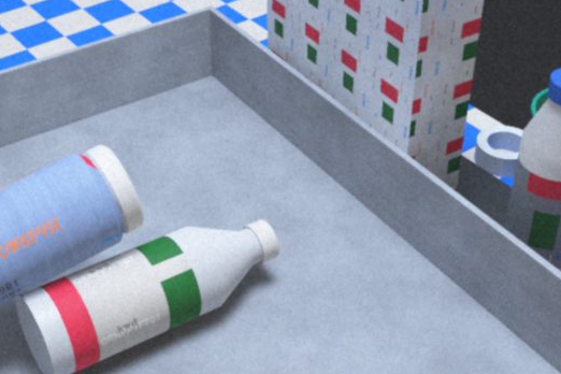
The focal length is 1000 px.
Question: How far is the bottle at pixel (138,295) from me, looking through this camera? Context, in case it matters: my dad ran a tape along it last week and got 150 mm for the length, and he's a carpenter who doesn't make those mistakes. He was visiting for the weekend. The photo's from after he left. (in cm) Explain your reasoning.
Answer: Physical span = 15.0 cm (given)
Edge pixels: (27, 342), (273, 232)
Apparent span = sqrt((273 - 27)^2 + (342 - 232)^2) = 269 px
Depth = focal length * physical span / apparent span = 1000 * 15.0 / 269 = 55.8 cm
